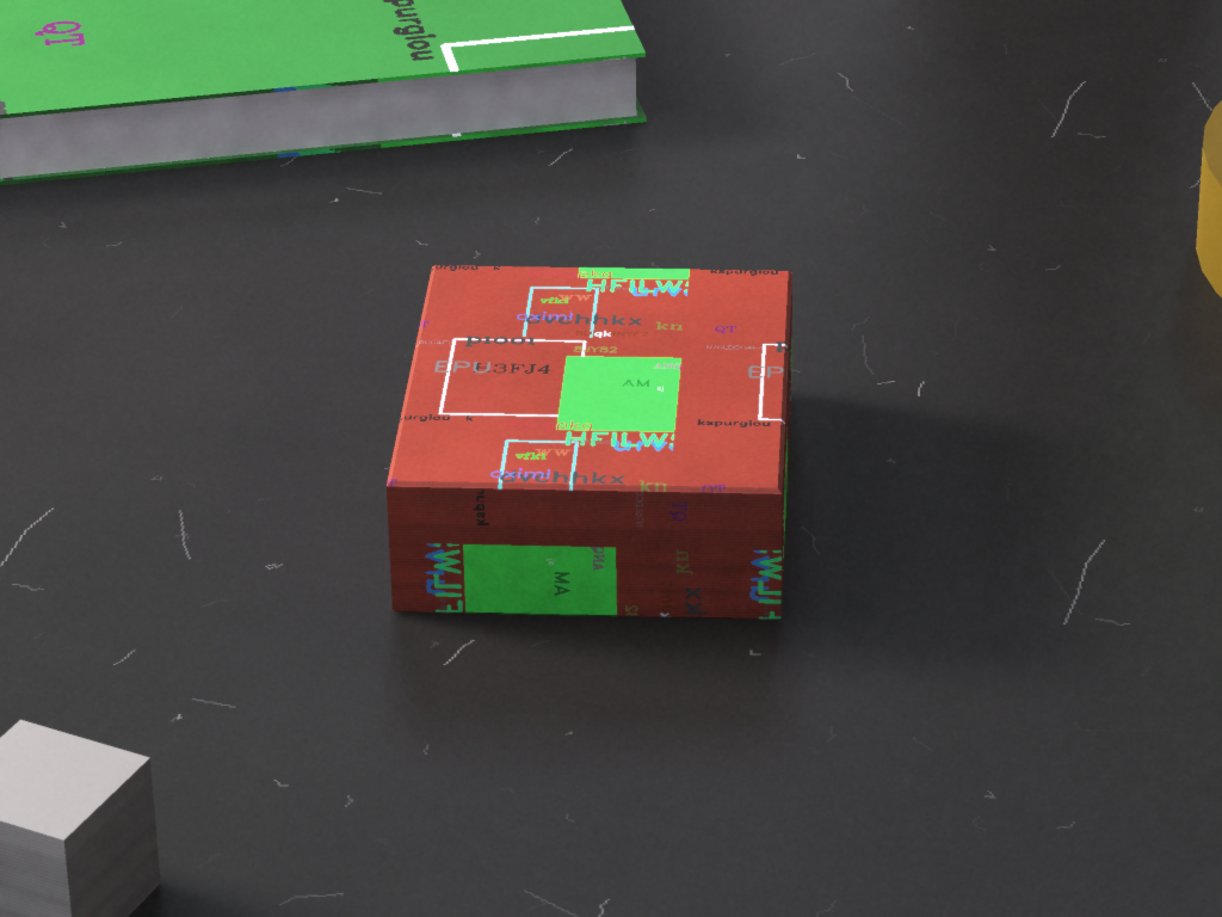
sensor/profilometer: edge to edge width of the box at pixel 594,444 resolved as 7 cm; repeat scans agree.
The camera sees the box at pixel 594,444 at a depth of 73 cm.
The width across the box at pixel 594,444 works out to 7 cm.
